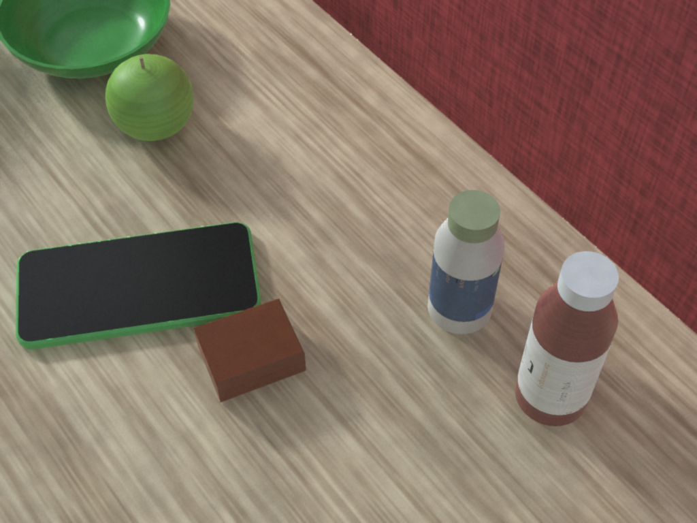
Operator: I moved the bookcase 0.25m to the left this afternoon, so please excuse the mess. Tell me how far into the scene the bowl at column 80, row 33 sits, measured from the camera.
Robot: 0.843m.
